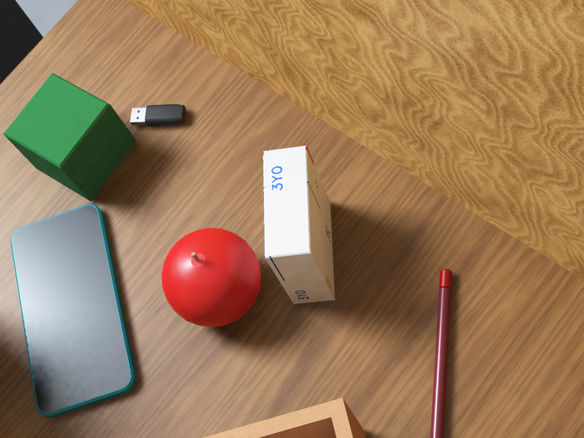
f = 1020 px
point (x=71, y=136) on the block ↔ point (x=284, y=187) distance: 0.168 m
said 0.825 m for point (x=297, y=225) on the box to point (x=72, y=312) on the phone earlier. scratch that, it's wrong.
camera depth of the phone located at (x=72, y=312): 0.678 m
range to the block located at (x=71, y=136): 0.679 m
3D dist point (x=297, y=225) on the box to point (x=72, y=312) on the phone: 0.185 m
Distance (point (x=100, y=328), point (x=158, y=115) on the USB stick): 0.16 m
